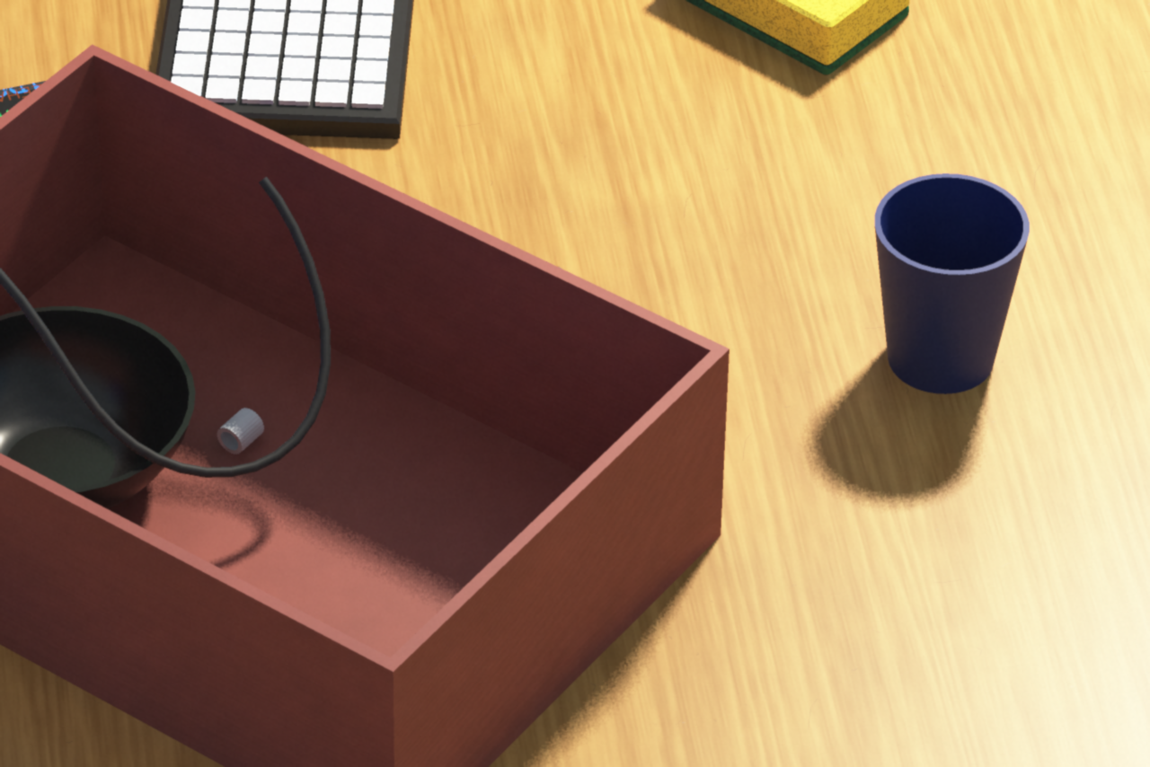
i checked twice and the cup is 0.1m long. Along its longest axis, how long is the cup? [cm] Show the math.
Real span ≈ 10.0 cm (as stated)
There's nothing to calculate: the length is 10.0 cm.
